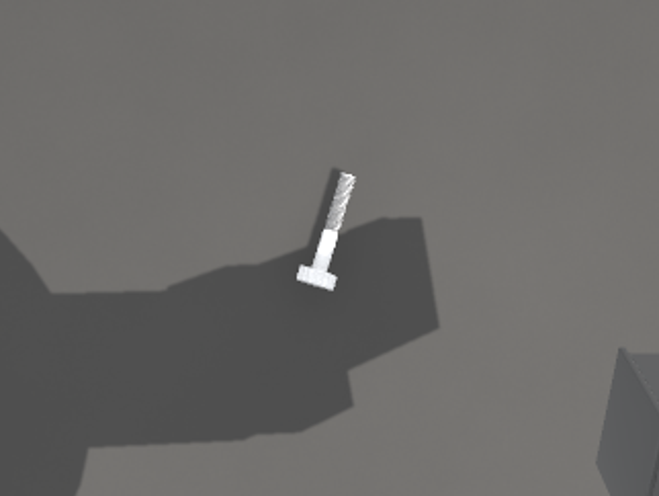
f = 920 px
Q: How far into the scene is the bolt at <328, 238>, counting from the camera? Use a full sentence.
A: The camera is separated from the bolt at <328, 238> by 17.2 cm.
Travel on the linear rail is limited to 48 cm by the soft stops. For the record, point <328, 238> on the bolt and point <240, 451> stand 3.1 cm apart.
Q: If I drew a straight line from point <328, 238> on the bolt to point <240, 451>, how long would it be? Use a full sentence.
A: Going straight from point <328, 238> on the bolt to point <240, 451> covers 3.1 cm.
